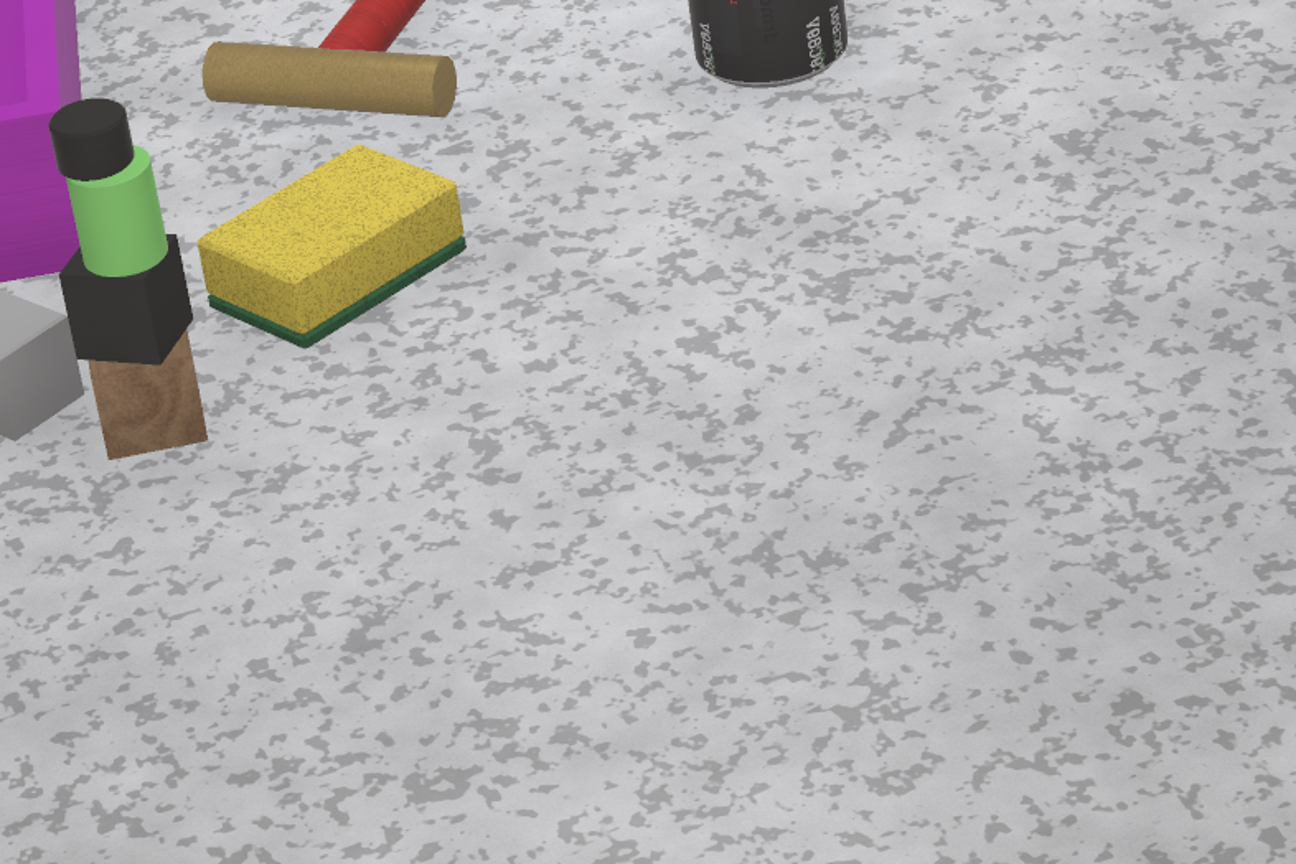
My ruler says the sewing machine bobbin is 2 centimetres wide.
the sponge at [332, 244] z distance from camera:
177 centimetres.
